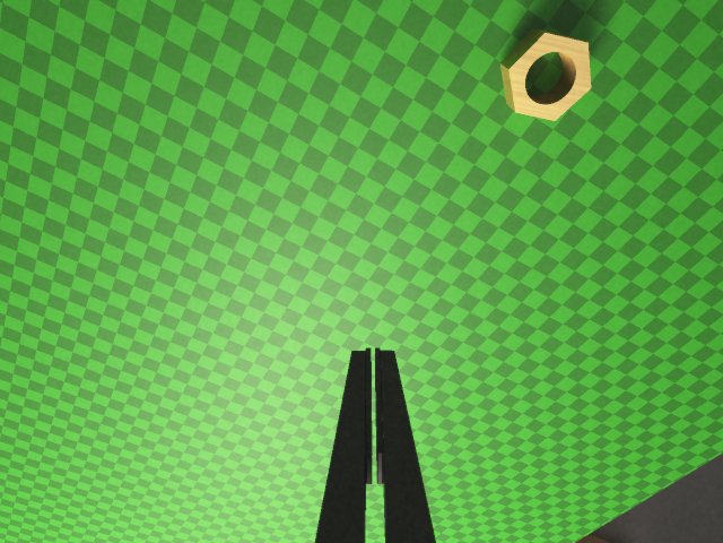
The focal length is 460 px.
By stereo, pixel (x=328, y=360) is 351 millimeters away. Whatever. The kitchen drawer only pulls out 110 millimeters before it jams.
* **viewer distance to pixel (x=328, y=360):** 351 millimeters
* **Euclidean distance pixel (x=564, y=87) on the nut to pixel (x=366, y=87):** 100 millimeters
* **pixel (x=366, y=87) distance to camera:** 243 millimeters
